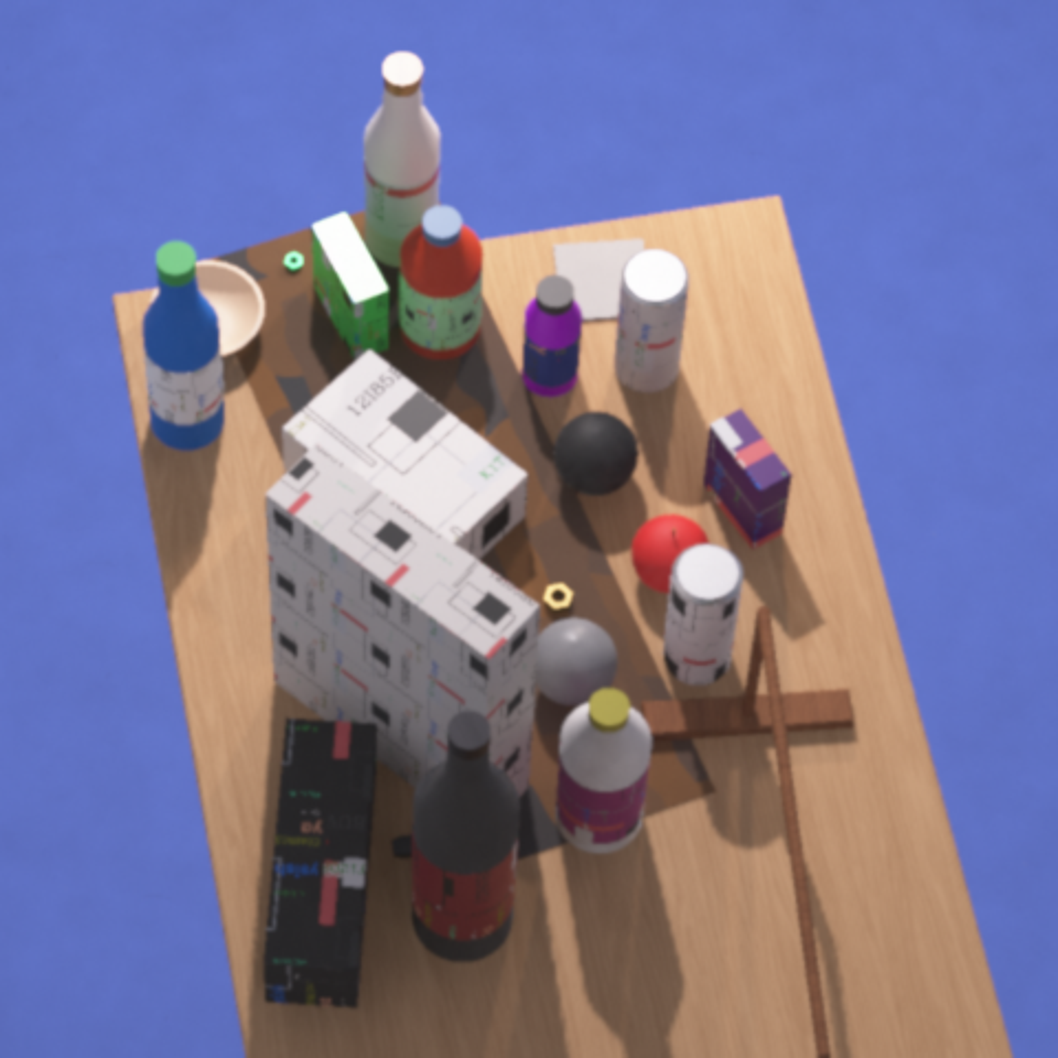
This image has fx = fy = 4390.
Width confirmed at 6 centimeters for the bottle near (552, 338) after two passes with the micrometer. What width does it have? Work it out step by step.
Physical size = 6.0 cm, as given
There's nothing to calculate: the width is 6.0 cm.
